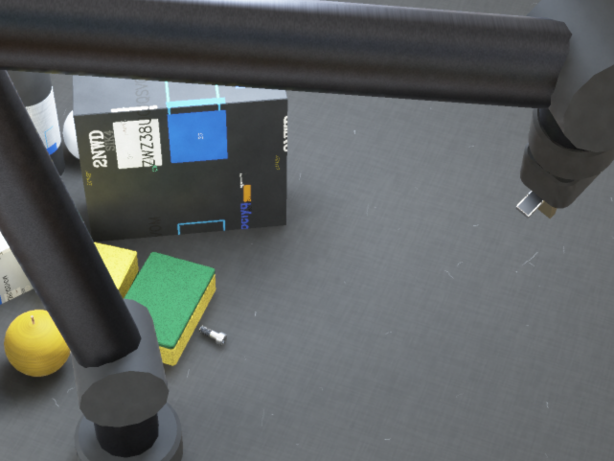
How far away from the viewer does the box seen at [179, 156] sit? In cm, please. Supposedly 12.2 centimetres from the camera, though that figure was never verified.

Close to 124.5 centimetres.

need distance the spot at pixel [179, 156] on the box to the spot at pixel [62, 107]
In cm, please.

About 28.8 centimetres, straight-line.

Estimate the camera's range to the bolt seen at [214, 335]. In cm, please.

Around 121.7 centimetres.

